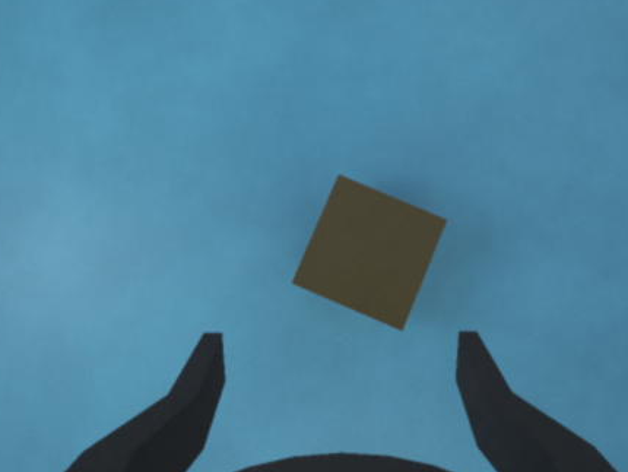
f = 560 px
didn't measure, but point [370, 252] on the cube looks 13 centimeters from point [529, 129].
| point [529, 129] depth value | 23.7 centimeters |
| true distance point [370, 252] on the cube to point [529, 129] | 10 centimeters |
